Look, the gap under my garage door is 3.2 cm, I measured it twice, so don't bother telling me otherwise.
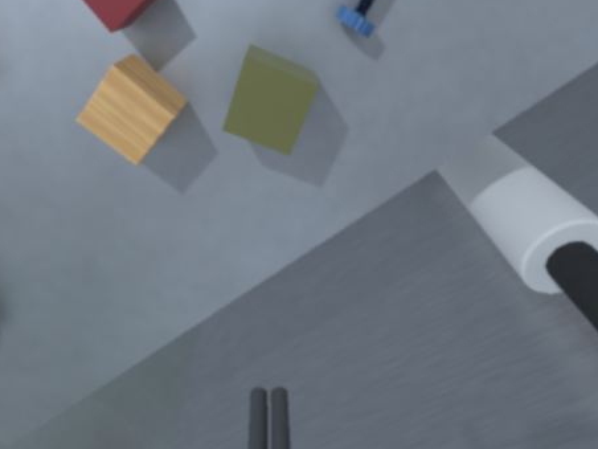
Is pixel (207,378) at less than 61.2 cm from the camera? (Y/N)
N

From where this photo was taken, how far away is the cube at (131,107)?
30 cm

